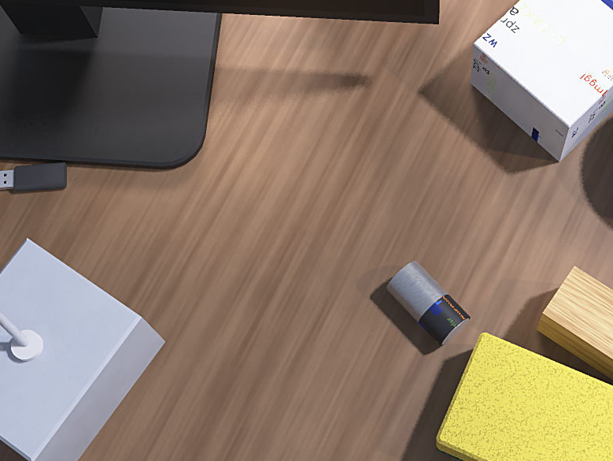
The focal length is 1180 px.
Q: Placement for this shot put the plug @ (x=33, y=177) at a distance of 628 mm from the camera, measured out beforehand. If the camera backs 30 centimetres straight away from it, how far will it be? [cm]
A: 92.8 centimetres.
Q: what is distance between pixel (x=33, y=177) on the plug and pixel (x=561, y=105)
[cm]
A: 27.6 centimetres.
